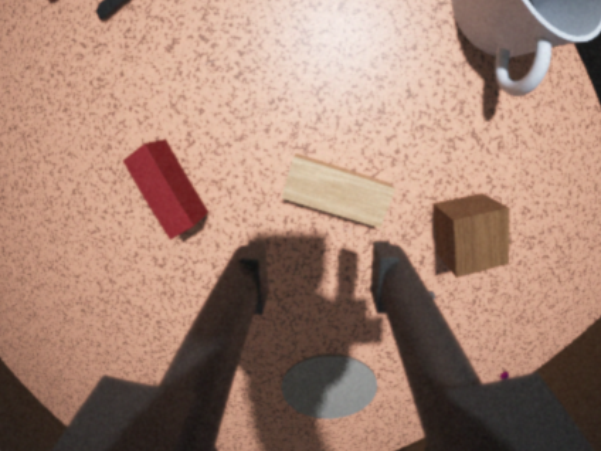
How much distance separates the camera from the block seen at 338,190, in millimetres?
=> 225
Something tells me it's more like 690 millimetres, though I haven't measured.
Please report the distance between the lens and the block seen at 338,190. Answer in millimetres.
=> 225
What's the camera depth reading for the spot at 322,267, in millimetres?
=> 268
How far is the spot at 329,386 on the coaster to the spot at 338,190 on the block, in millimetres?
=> 204
